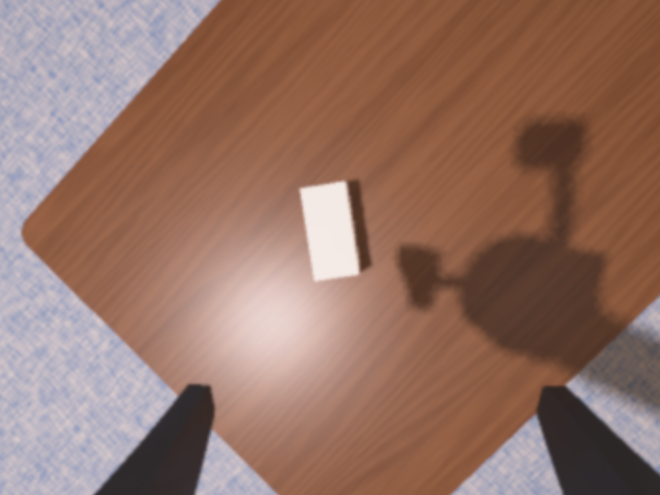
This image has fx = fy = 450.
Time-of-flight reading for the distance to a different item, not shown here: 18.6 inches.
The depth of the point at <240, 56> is 14.2 inches.
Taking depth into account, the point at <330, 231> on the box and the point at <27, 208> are 10.1 inches apart.
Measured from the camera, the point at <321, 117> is 13.9 inches away.
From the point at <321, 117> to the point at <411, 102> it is 2.8 inches.
